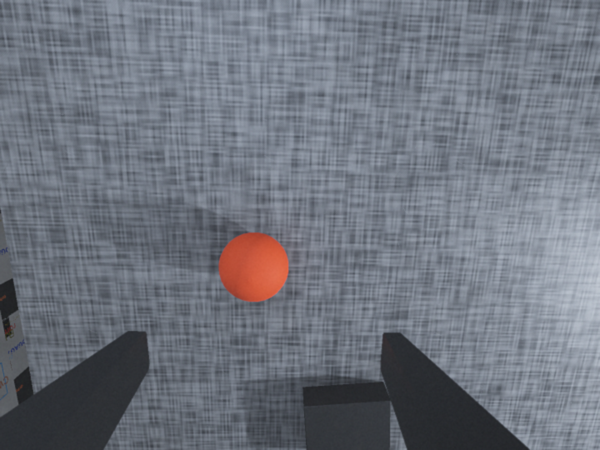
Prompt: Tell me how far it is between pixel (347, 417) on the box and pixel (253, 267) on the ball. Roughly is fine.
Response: Around 19 centimetres.

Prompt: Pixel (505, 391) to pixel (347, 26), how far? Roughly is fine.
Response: Around 39 centimetres.

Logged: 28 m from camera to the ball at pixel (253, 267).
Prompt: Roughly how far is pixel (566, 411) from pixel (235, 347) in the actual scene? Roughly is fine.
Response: Around 36 centimetres.

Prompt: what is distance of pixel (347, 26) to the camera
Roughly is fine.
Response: Around 29 centimetres.

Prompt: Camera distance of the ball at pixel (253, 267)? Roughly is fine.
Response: 28 m can't be right. It looks like about 28 centimetres.

